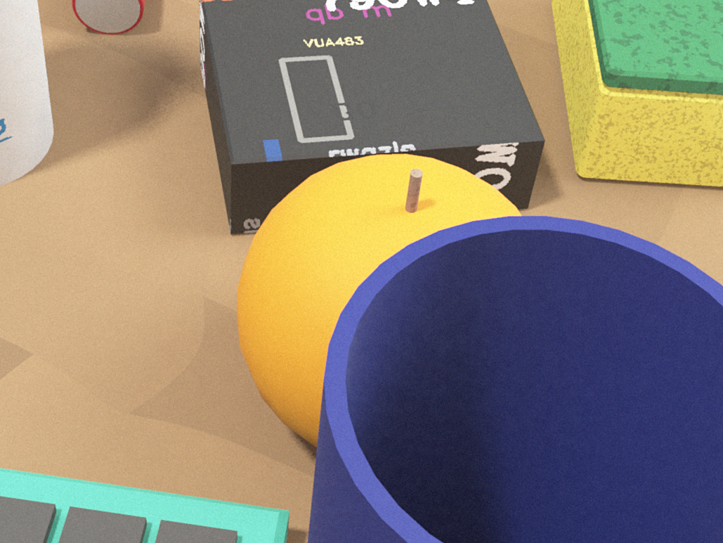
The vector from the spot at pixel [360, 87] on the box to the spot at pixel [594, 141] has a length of 67 millimetres.
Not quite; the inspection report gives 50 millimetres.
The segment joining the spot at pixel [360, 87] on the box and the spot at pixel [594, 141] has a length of 50 millimetres.
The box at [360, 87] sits 259 millimetres from the camera.
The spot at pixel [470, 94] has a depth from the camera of 260 millimetres.
